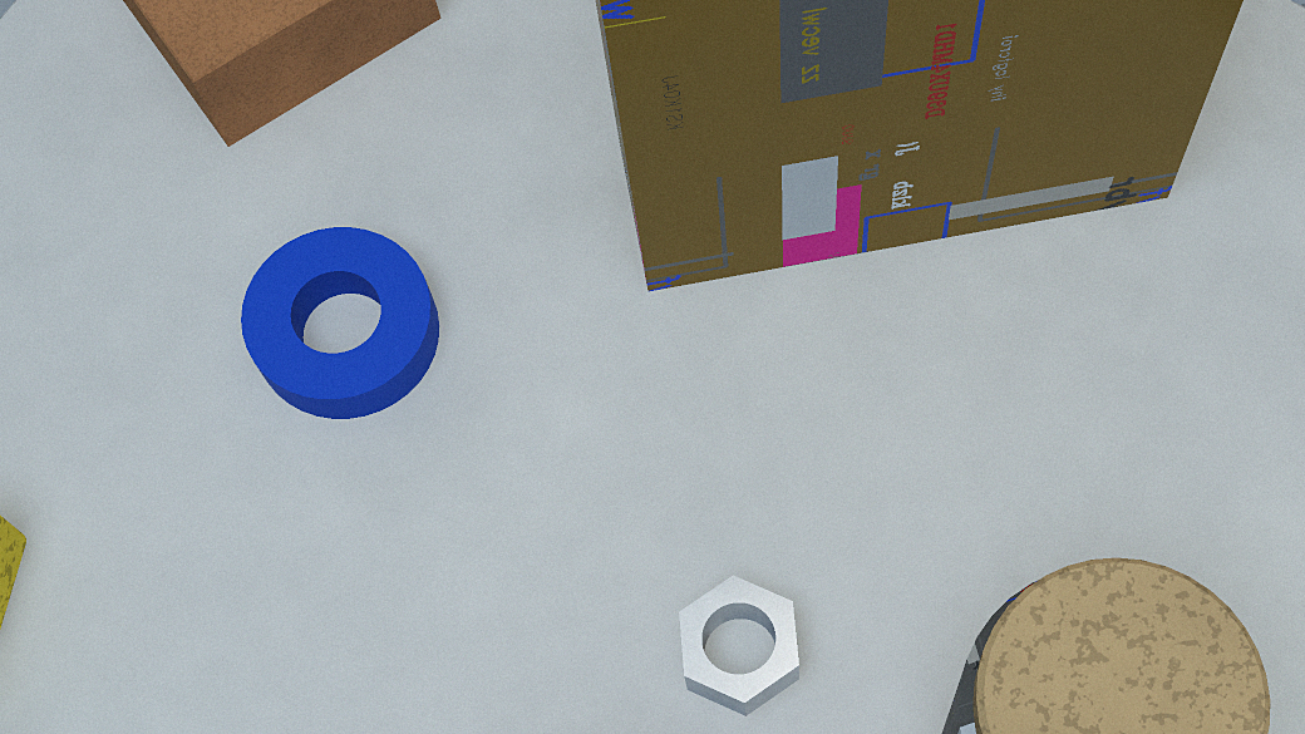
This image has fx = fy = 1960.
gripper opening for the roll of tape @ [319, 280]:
2.6 inches
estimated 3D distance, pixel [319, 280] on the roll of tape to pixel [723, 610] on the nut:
7.5 inches
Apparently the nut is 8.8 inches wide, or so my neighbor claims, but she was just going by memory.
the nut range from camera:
26.2 inches
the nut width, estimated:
1.5 inches
